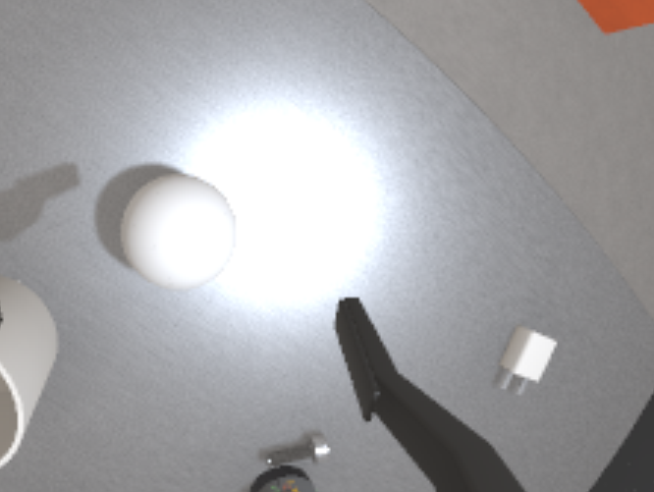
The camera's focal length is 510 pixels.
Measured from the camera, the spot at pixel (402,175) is 0.36 metres away.
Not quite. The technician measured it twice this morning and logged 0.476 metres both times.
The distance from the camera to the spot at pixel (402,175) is 0.476 metres.
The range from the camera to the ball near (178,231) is 0.329 metres.
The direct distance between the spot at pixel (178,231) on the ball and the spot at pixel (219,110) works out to 0.131 metres.
